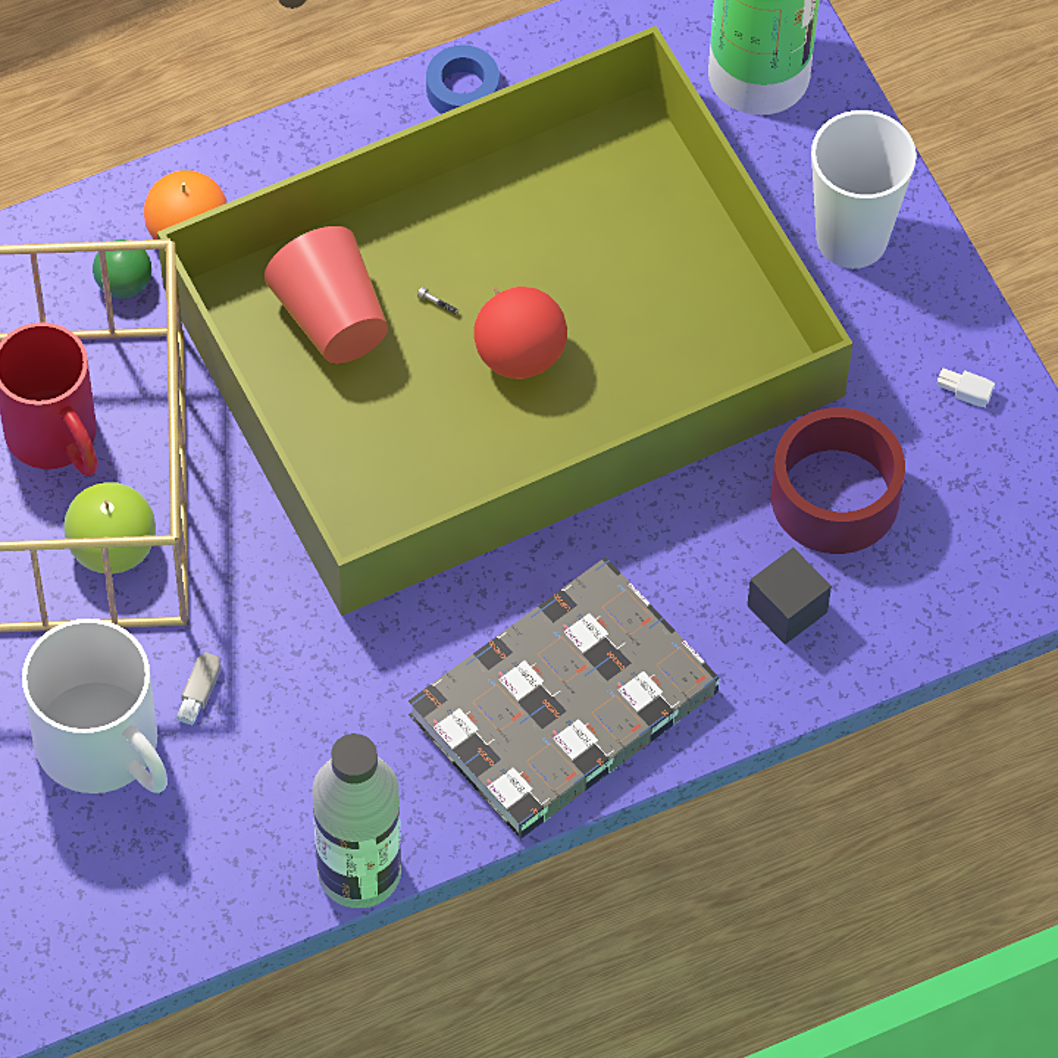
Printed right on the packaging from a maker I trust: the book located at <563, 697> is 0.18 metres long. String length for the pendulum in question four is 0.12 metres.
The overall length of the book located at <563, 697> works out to 0.18 metres.
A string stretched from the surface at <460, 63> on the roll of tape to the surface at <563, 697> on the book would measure 0.53 metres.
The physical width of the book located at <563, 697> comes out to 0.13 metres.
